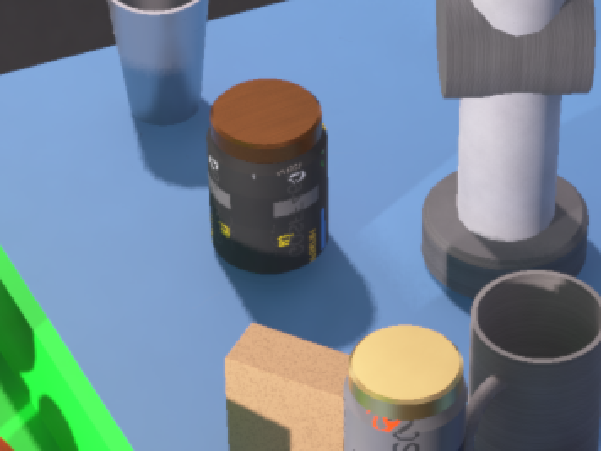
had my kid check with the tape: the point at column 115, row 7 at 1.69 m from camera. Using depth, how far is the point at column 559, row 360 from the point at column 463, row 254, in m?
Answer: 0.19
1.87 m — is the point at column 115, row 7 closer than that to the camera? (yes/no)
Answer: yes
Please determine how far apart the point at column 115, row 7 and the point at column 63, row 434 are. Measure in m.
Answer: 0.32
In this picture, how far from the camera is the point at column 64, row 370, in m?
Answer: 1.47
